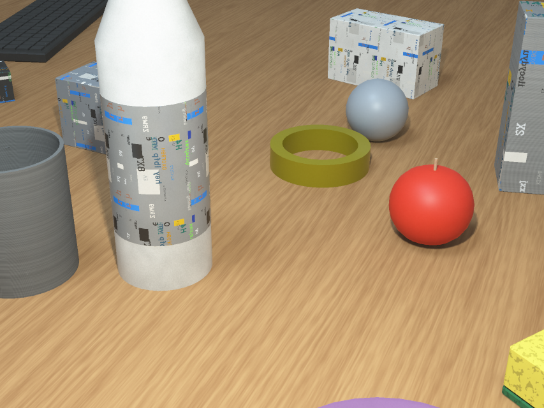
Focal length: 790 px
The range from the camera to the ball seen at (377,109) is 32 inches.
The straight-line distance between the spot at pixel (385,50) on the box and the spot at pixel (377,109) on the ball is 7.1 inches.
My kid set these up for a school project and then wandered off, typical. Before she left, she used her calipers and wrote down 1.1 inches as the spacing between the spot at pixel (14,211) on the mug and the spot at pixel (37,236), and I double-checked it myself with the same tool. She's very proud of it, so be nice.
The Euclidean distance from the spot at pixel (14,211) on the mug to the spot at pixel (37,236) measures 1.1 inches.
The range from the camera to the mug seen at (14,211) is 21.6 inches.
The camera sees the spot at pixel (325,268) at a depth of 24.4 inches.
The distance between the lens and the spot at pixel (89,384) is 19.6 inches.
